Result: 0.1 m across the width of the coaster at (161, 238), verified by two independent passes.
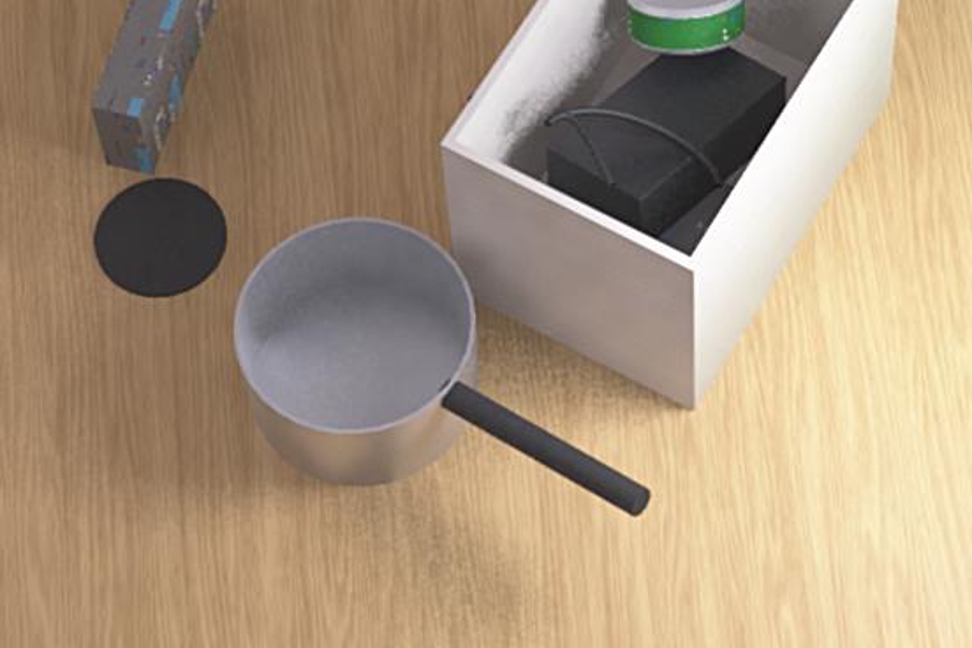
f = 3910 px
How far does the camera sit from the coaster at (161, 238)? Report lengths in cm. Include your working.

Actual size: about 10.0 cm (given)
Edges: (94, 237), (226, 237)
Apparent size = 226 - 94 = 132 px
Depth = focal length * actual size / apparent size = 3910 * 10.0 / 132 = 296.2 cm
